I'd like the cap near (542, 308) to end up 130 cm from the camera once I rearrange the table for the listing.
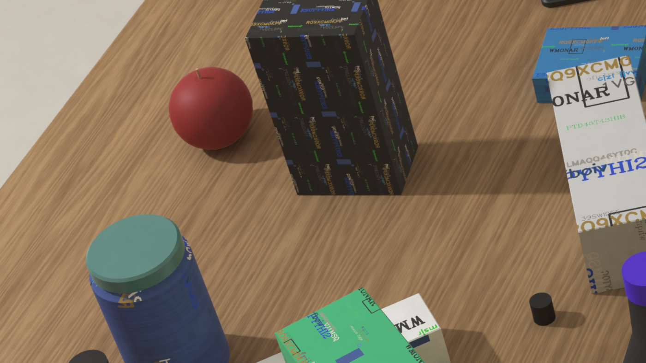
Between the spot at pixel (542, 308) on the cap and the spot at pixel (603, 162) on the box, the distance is 13 cm.
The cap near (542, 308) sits 148 cm from the camera.
